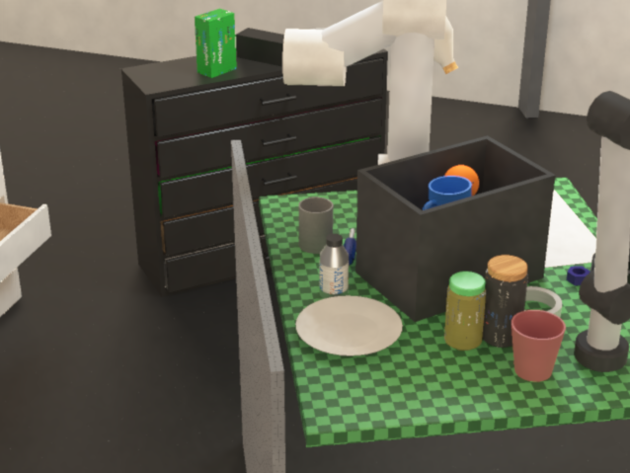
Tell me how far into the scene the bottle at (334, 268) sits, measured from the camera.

Estimated at 2.1 meters.

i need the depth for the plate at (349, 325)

Depth: 2.06 meters.

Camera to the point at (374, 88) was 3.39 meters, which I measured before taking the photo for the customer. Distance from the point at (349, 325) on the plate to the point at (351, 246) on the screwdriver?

Straight line: 0.24 meters.

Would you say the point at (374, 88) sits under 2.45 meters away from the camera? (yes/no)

no

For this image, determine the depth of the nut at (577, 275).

It's 2.16 meters away.

